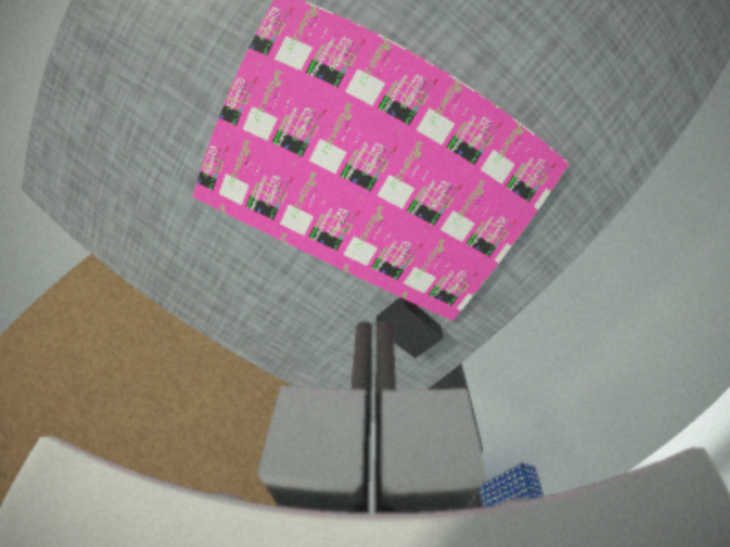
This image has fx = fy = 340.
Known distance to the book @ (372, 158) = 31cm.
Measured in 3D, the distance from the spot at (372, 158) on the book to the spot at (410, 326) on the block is 20cm.
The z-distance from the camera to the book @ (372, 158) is 31cm.
